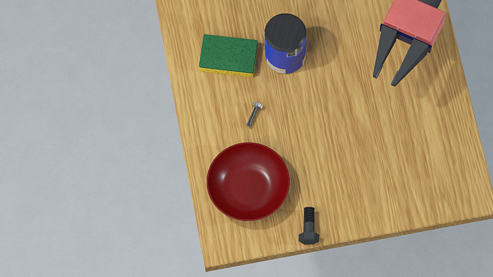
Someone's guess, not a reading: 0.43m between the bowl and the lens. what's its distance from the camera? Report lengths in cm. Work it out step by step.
Physical span ≈ 14.6 cm
Edge pixels: (206, 181), (289, 181)
Span in pixels = 289 - 206 = 83 px
Focal length ≈ 1630 px
Depth = focal length × physical span / span in pixels = 1630 × 14.6 / 83 = 286.7 cm
